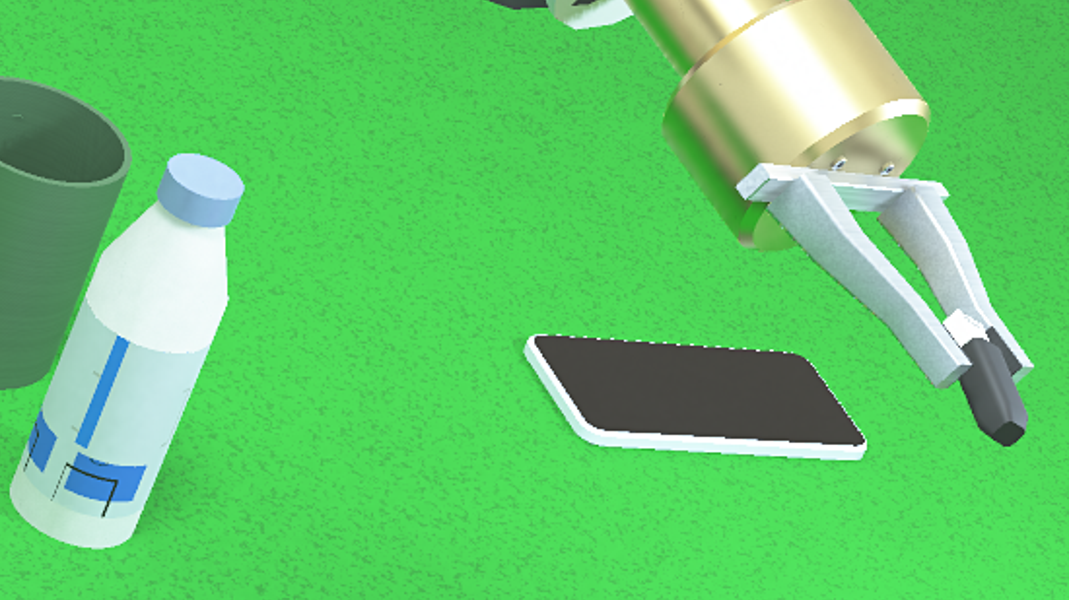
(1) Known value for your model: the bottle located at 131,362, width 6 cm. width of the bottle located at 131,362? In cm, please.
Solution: 6 cm.
